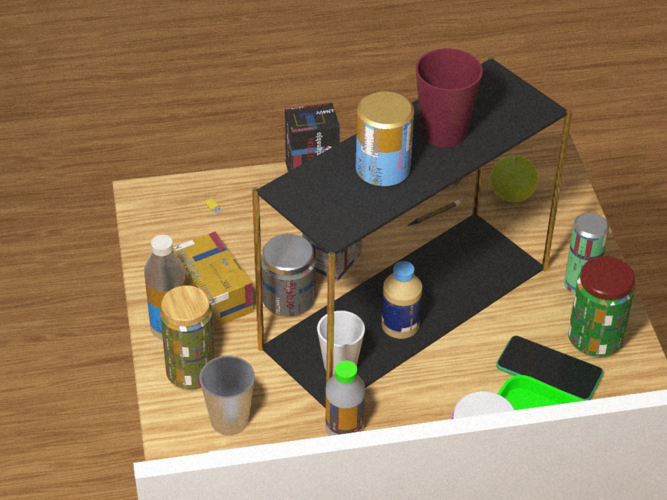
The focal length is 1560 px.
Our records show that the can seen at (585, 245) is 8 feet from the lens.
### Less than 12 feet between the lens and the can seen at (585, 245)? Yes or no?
yes

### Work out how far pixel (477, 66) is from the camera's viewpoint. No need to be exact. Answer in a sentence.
The camera is 7 feet from pixel (477, 66).

